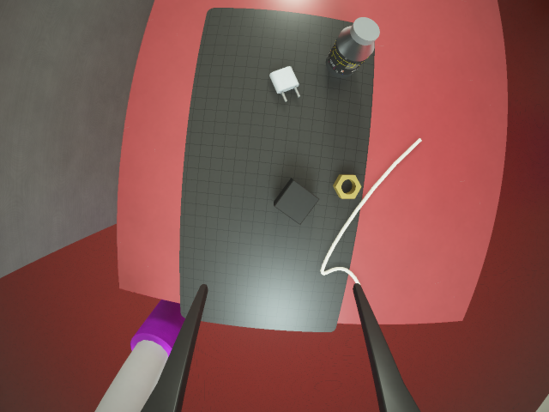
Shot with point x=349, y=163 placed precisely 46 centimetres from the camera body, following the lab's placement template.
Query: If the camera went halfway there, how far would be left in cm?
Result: 23 centimetres
